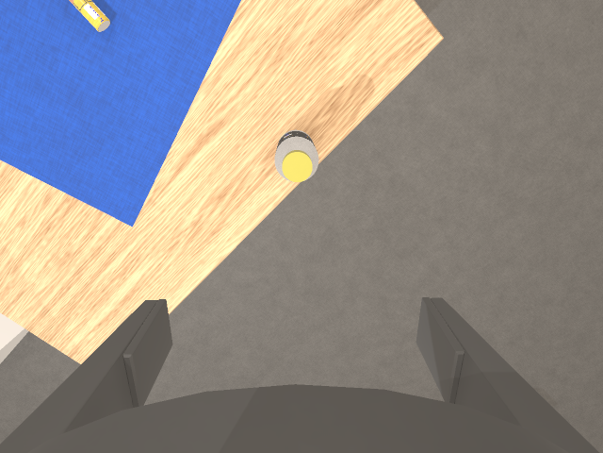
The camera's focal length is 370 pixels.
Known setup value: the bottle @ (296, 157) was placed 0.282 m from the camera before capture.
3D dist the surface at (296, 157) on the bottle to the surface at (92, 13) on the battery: 0.226 m.
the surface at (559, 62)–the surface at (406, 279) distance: 0.707 m.
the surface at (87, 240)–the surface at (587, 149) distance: 1.227 m.
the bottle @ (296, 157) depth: 0.282 m.
